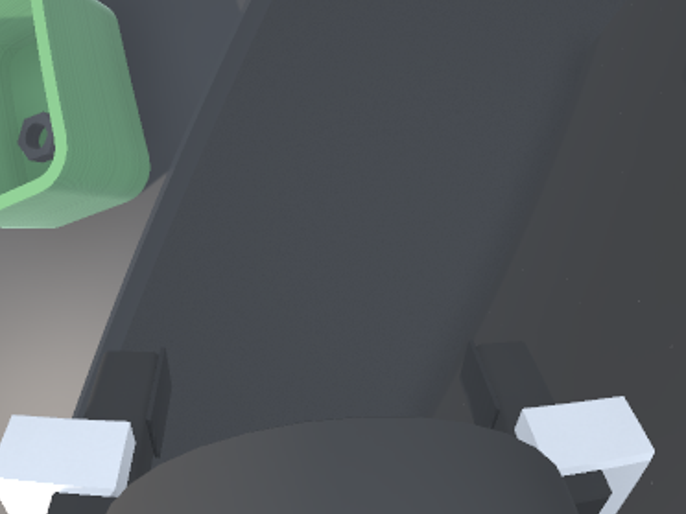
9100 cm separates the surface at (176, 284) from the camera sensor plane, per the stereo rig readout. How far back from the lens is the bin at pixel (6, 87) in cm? Approximately 31 cm.
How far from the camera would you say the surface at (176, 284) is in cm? 9100 cm can't be right. It looks like about 100 cm.
